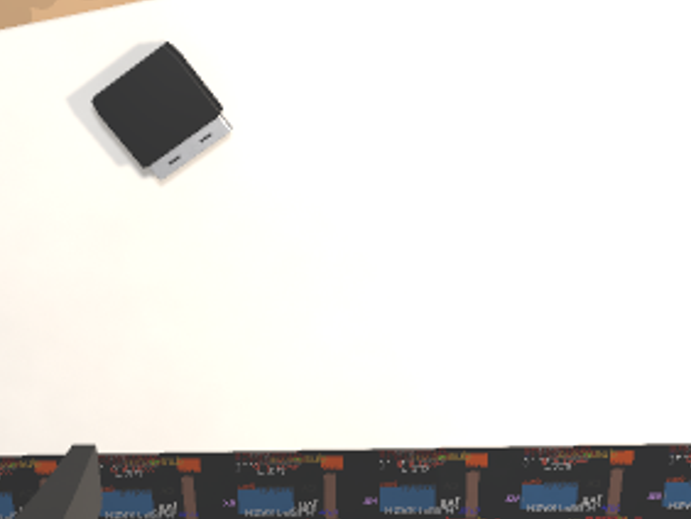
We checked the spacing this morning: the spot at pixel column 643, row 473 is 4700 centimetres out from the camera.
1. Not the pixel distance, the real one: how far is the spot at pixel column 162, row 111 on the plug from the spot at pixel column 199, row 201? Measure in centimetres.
About 4.1 centimetres.
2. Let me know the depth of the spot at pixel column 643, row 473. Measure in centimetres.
Roughly 161.2 centimetres. The 4700 centimetres figure must have the wrong number or unit.
